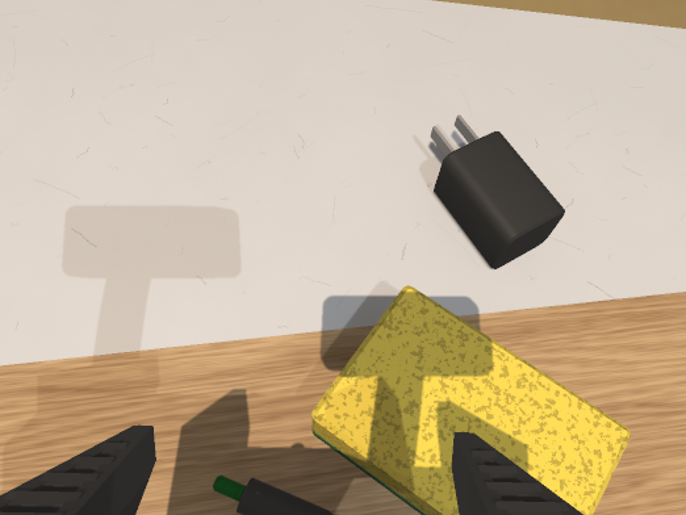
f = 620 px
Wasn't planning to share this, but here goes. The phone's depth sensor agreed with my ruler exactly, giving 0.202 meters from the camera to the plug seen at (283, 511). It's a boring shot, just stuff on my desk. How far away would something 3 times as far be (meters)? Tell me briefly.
It works out to 0.606 meters.
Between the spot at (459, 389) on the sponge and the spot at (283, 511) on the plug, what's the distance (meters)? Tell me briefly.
Straight line: 0.07 meters.
